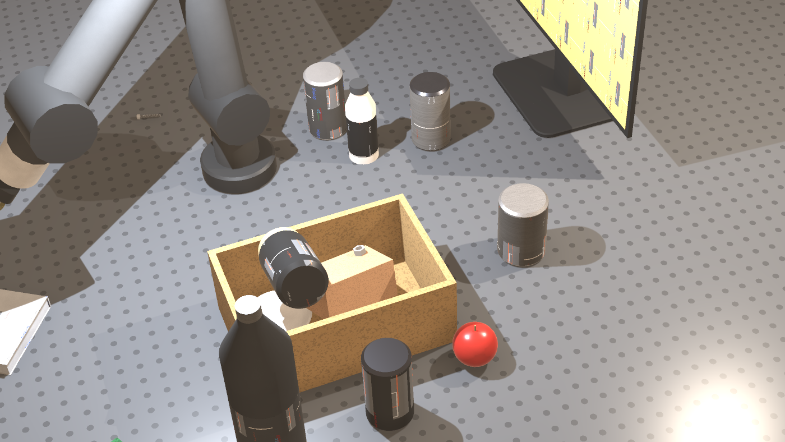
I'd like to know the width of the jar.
7 cm, roughly.
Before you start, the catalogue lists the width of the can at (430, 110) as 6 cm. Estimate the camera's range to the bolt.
Depth: 203 cm.
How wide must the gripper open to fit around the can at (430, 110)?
Based on your figure, 6 cm.
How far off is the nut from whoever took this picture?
It's 167 cm away.
